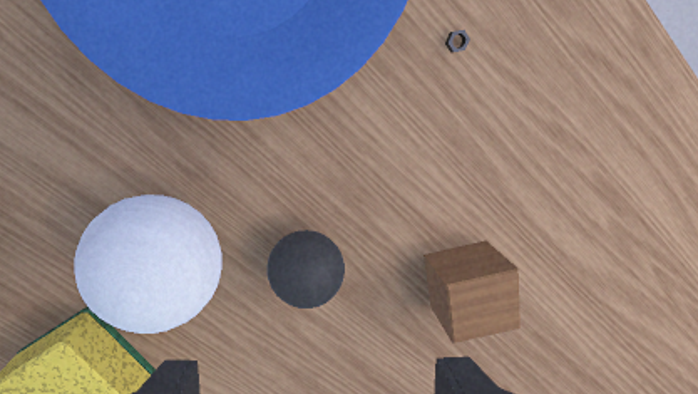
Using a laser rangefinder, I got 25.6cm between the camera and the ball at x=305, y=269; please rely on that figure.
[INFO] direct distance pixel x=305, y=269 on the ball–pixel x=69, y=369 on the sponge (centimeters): 17.6
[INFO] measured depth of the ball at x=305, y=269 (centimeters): 25.6
